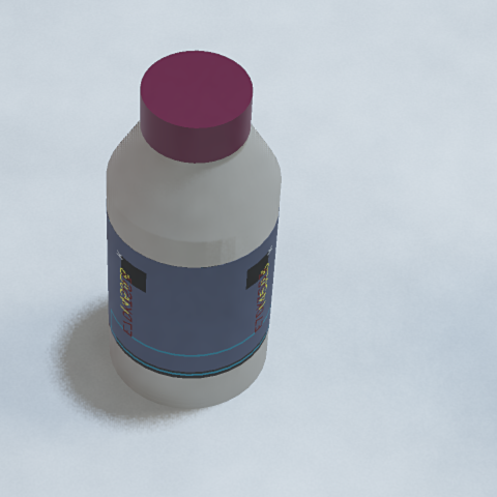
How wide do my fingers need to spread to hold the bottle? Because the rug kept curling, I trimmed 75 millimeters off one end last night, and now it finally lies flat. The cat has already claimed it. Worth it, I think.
48 millimeters
